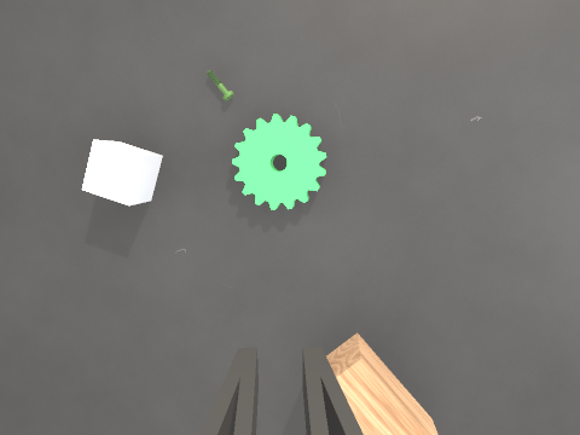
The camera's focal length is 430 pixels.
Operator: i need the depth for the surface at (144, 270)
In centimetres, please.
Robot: Maybe 23 cm.
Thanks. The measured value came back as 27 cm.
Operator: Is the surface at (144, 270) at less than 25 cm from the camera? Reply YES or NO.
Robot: NO
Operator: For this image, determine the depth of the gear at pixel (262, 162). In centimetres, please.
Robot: 24 cm from the camera.
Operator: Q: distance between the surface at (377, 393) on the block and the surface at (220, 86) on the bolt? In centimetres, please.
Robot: 19 cm
